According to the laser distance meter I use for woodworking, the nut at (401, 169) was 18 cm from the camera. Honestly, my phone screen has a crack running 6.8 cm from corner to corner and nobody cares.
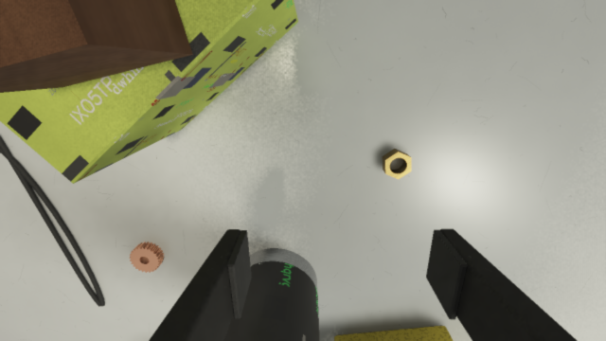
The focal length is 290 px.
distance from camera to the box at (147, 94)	8 cm.
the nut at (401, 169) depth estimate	18 cm.
